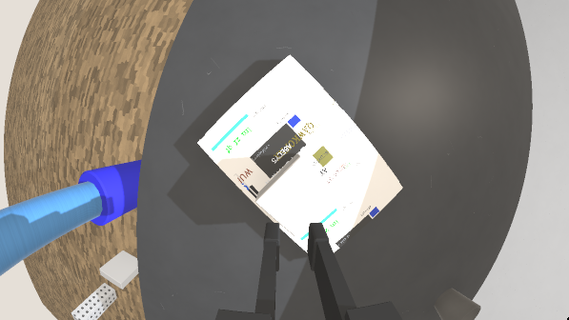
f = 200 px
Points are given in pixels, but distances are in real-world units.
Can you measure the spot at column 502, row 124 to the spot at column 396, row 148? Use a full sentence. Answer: As the crow flies, the spot at column 502, row 124 to the spot at column 396, row 148 is 29 cm.
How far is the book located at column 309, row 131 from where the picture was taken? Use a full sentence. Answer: Measured from the camera, the book located at column 309, row 131 is 21 cm away.
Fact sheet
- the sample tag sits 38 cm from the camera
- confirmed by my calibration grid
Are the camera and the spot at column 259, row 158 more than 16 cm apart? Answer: yes
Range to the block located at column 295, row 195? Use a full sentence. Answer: The block located at column 295, row 195 is at a depth of 19 cm.
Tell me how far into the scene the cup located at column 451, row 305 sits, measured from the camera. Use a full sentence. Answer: The camera is separated from the cup located at column 451, row 305 by 23 cm.
